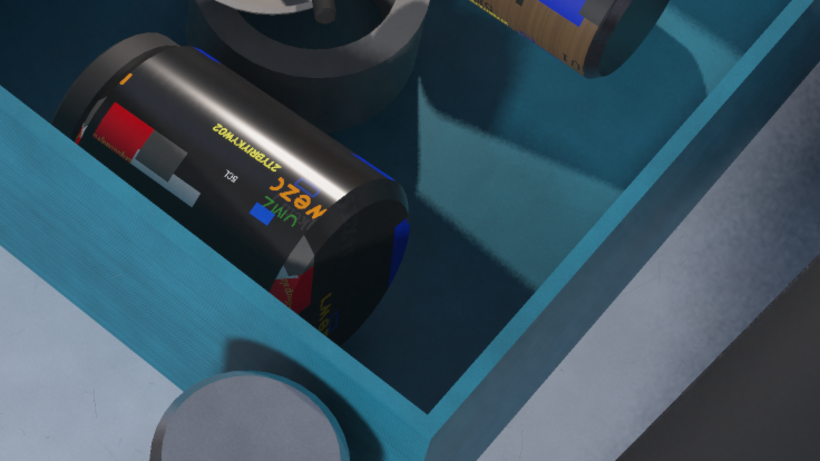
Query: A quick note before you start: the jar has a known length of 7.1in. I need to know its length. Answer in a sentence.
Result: The true length of the jar, not its pixel size, is 7.1in.
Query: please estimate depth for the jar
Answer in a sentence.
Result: The camera depth at the jar is 50.3in.
